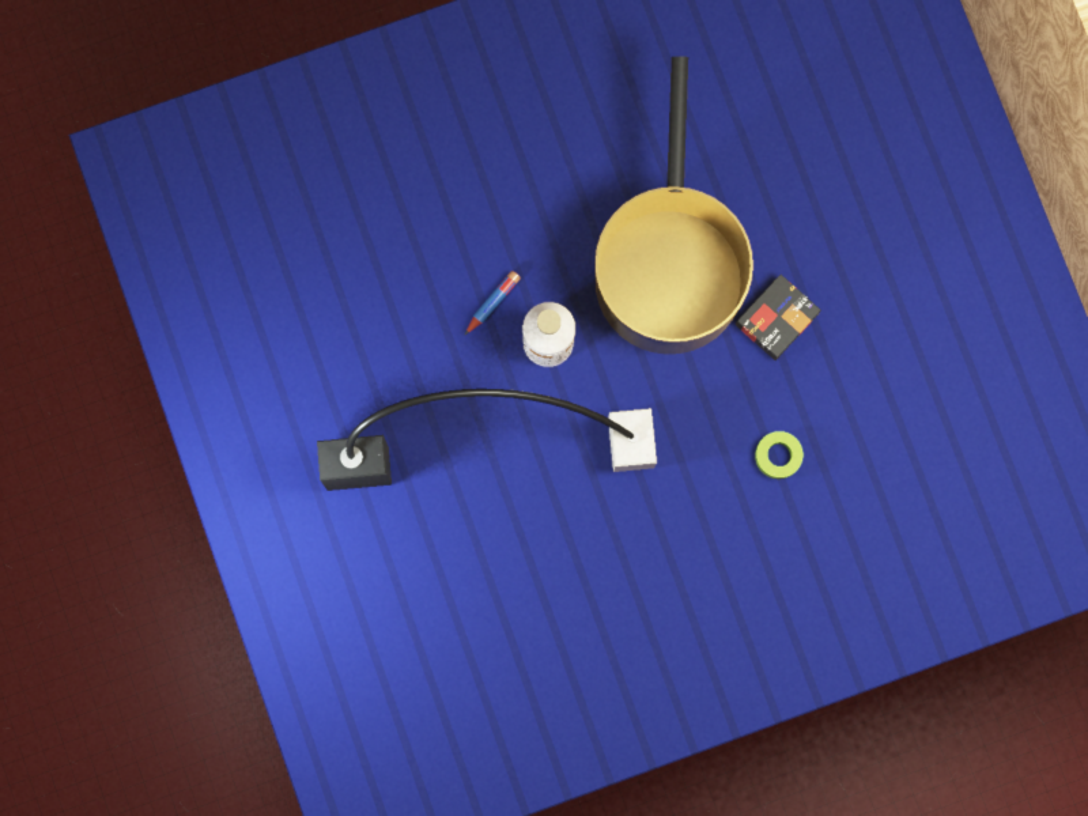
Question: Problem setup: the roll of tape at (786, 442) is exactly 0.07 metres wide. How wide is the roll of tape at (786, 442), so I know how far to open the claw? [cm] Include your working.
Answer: True size ≈ 7.0 cm, as given
No estimate is needed, so the answer is 7.0 cm.
